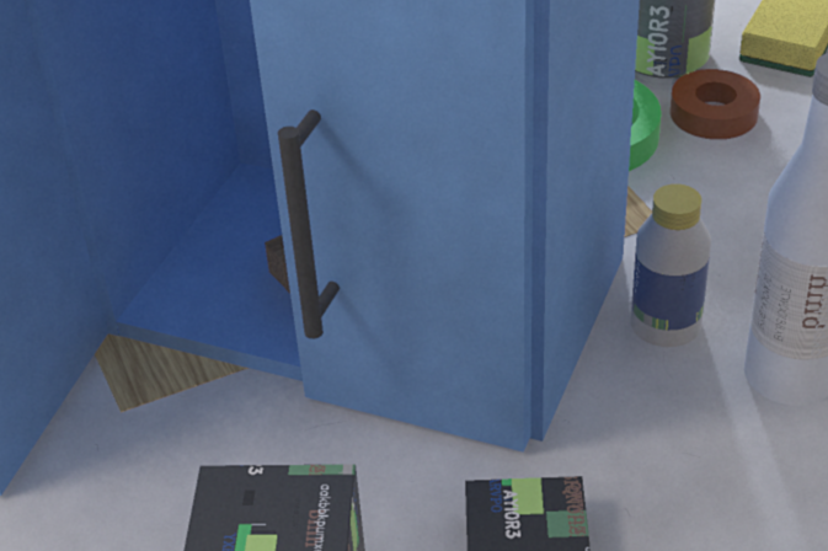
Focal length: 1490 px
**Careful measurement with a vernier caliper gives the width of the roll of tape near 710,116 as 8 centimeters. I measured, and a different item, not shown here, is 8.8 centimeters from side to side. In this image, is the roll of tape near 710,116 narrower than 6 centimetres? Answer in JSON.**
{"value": false}

